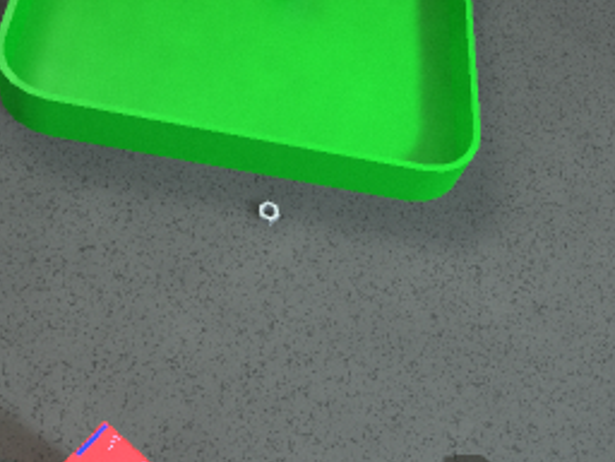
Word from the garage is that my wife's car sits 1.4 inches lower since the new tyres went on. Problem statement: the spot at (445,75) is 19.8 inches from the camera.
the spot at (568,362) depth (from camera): 16.8 inches
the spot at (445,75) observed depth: 19.8 inches
